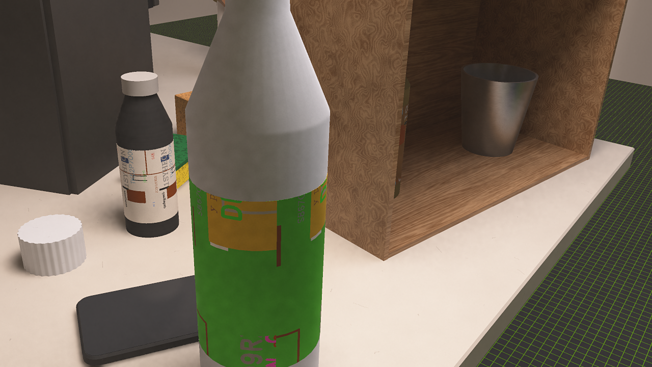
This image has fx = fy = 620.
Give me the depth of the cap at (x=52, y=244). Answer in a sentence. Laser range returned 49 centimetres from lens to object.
I'll go with the given 49 centimetres.
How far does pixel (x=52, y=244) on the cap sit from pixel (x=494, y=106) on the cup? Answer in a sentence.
I get 49.3 centimetres.
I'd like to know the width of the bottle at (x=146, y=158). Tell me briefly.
4.7 centimetres
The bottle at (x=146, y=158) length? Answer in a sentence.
It's 14.8 centimetres long.
